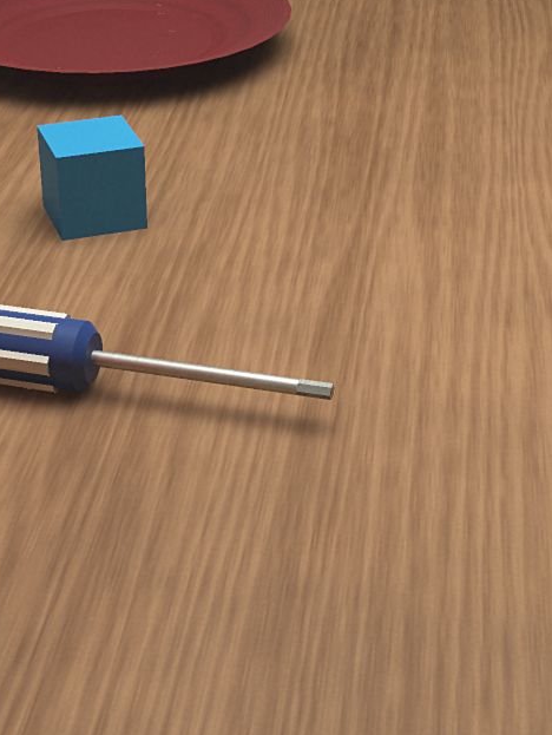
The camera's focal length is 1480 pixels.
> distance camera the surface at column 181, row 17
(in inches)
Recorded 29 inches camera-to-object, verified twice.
29 inches
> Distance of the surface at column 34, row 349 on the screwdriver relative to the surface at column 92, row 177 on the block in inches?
4.4 inches
